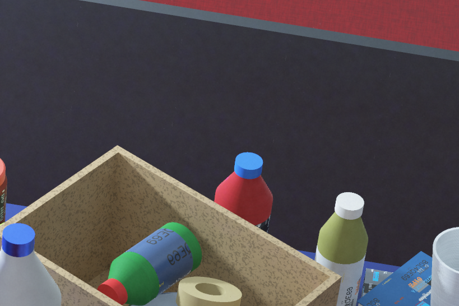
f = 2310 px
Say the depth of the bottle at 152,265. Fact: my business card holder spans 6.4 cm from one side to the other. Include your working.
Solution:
Physical size ~ 5.6 cm
Edge pixels: (133, 245), (165, 290)
Apparent size = sqrt((165 - 133)**2 + (290 - 245)**2) = 55 px
Depth = focal length * physical size / apparent size = 2310 * 5.6 / 55 = 235.2 cm
